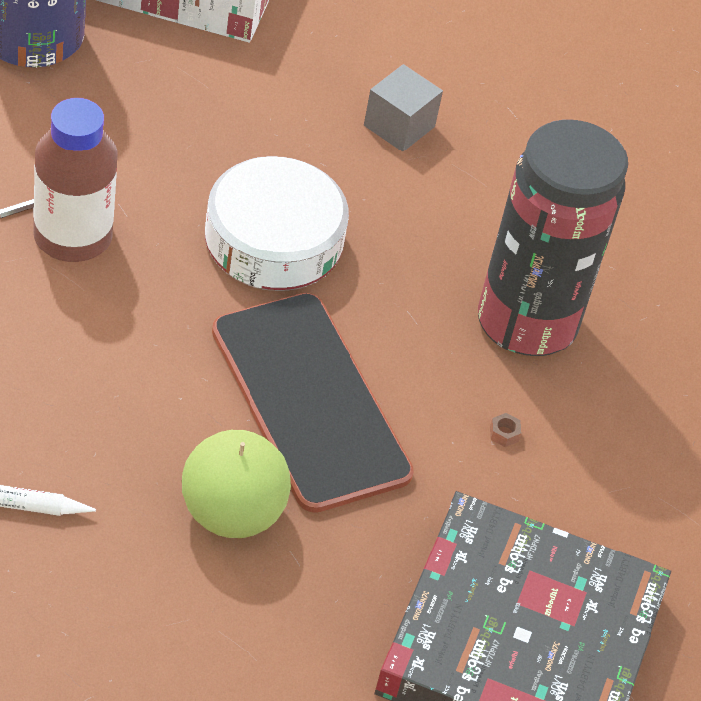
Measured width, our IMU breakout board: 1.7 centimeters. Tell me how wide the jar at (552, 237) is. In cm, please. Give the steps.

Distance from the camera: about 127.1 cm
Edge pixels: (501, 220), (603, 254)
Size in the image = sqrt((603 - 501)^2 + (254 - 220)^2) = 108 px
Focal length: about 2250 px
Real size = distance from the camera * size in the image / focal length = 127.1 * 108 / 2250 = 6.1 cm
